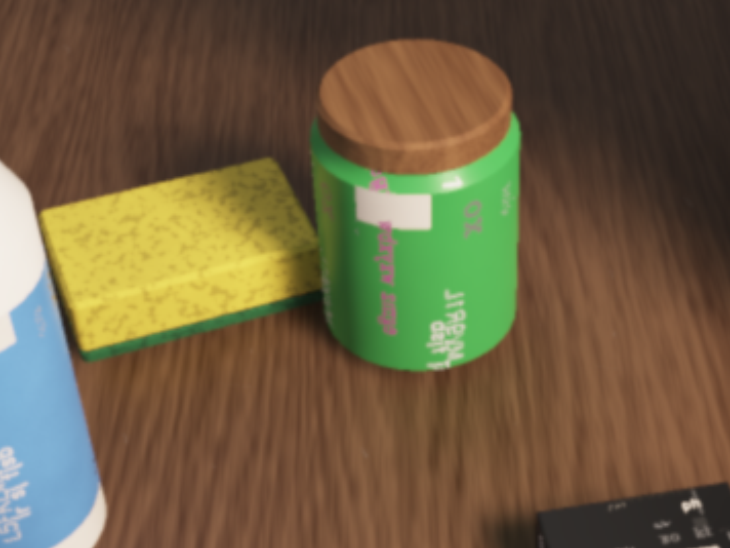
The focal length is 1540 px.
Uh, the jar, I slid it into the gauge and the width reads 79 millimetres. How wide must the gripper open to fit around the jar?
Edge to edge, the jar spans 79 millimetres.

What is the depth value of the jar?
The camera sees the jar at a depth of 579 millimetres.

